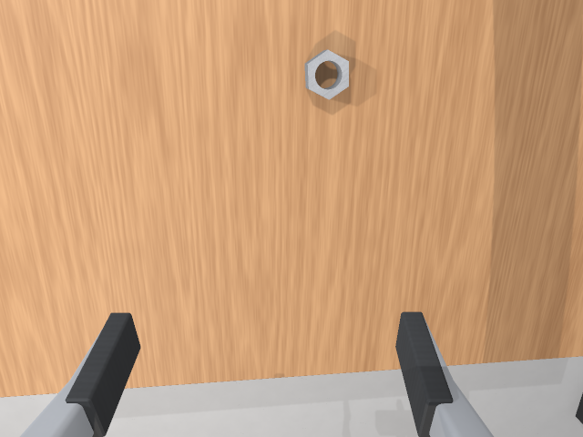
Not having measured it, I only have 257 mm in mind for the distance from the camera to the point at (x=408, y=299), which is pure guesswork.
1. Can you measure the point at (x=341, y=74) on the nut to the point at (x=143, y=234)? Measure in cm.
17.3 centimetres
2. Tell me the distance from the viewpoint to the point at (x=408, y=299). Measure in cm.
34.4 centimetres
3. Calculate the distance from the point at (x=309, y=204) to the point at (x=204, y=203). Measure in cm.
7.4 centimetres
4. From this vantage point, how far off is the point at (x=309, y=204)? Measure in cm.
30.6 centimetres
